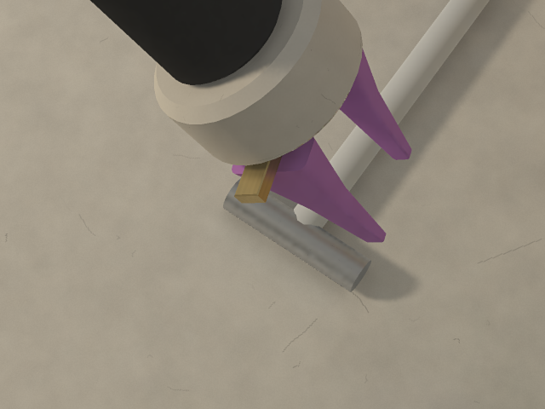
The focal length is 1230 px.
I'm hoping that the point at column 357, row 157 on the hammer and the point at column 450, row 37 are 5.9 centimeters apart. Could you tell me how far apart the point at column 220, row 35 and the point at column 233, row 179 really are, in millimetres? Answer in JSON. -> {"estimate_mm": 492}
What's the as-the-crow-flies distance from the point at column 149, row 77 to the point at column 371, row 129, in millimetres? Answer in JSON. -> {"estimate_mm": 446}
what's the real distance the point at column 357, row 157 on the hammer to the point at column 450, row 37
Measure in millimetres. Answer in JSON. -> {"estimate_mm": 123}
